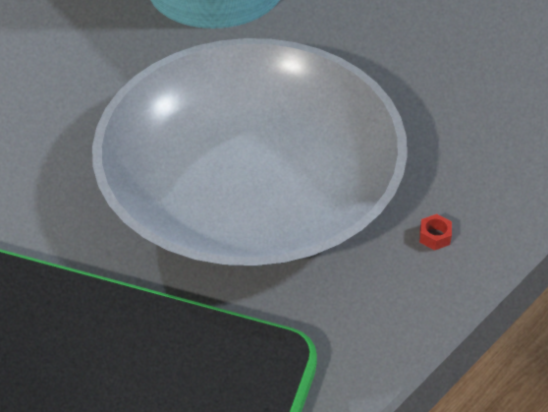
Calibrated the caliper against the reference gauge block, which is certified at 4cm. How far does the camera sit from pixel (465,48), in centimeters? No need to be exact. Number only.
39
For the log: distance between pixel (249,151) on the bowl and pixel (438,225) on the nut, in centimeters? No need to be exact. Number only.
7
